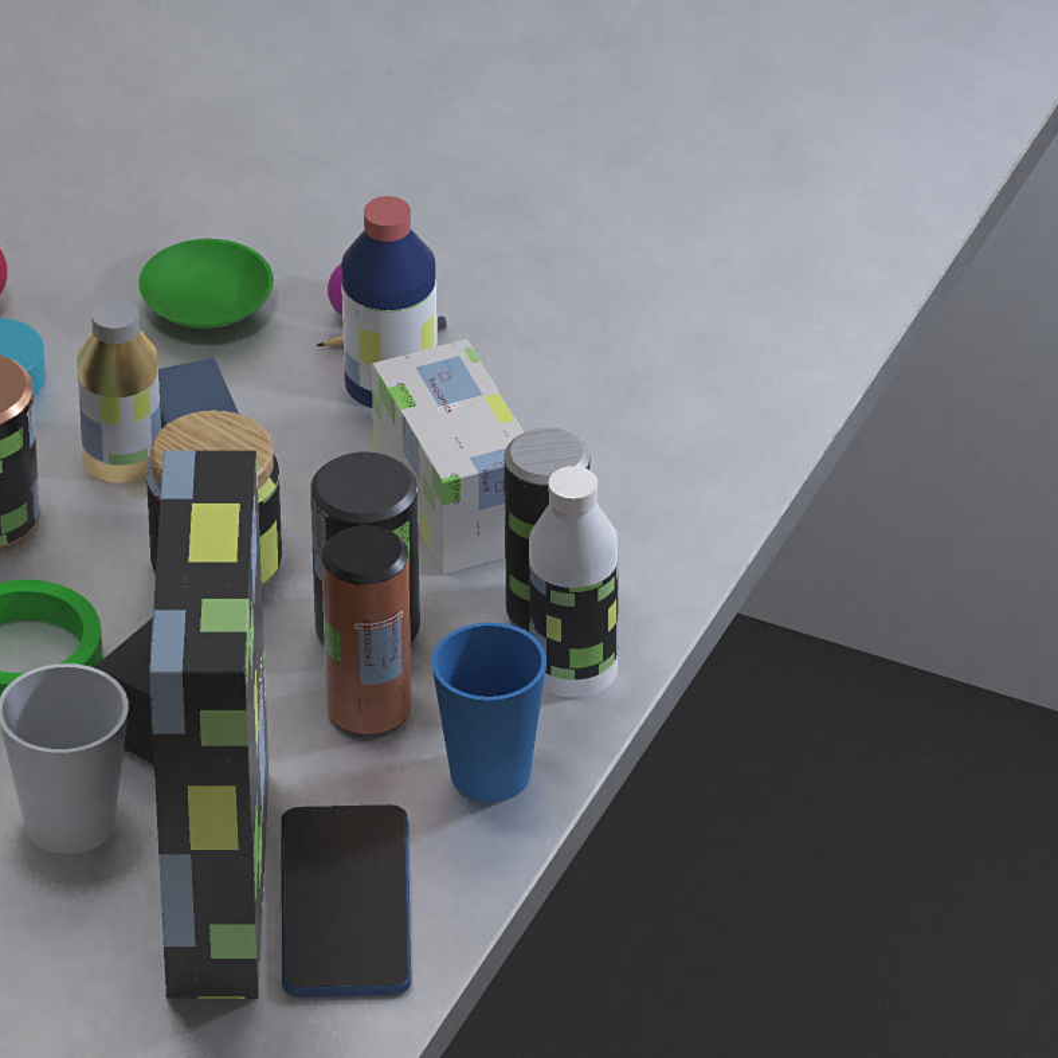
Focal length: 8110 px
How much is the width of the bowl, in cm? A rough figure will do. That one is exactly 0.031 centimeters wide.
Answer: It looks closer to 9 centimeters, so I'd double-check that 0.031 centimeters.
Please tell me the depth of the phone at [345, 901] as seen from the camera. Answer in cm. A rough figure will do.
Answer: 490 centimeters.
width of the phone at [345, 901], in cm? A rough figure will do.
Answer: 8 centimeters.
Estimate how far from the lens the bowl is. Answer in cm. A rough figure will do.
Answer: 534 centimeters.
